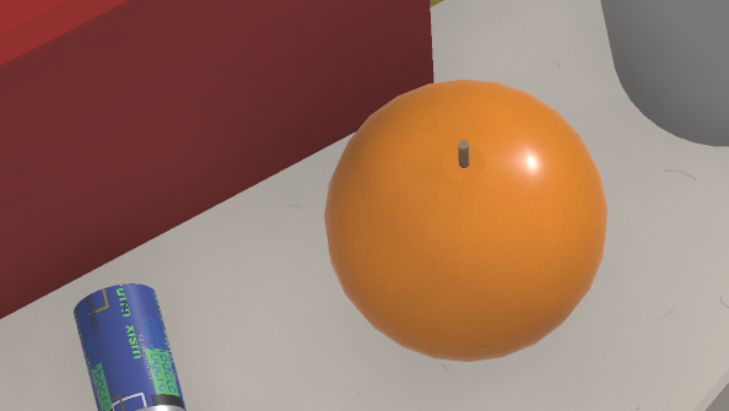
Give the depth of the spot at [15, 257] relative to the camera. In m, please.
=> approx. 0.859 m
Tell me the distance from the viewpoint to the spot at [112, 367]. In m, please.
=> approx. 0.855 m
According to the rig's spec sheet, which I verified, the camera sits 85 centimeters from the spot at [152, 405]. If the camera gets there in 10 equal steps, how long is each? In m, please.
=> 0.085 m
